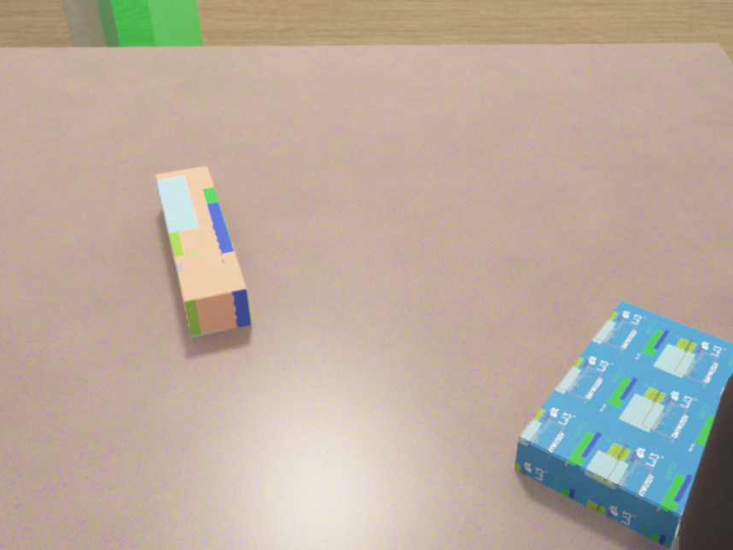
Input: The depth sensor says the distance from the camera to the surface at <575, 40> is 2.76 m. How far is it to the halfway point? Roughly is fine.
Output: 1.38 m
